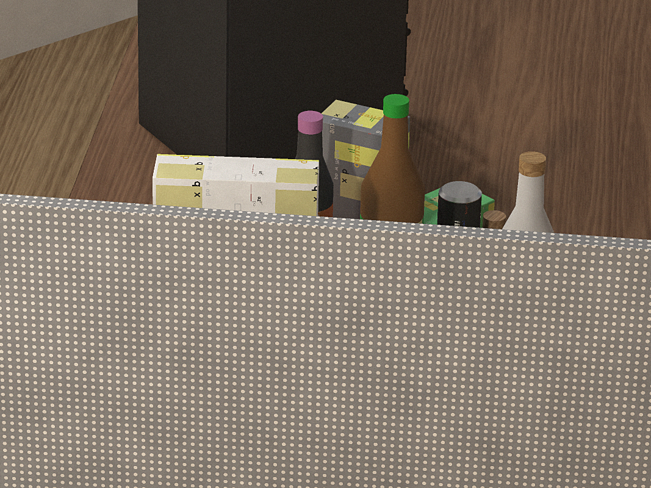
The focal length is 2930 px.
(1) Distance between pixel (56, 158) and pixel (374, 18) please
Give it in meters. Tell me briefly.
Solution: Just about 1.91m.
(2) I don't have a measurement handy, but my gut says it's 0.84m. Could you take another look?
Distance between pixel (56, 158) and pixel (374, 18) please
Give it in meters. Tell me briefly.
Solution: Around 1.91m.
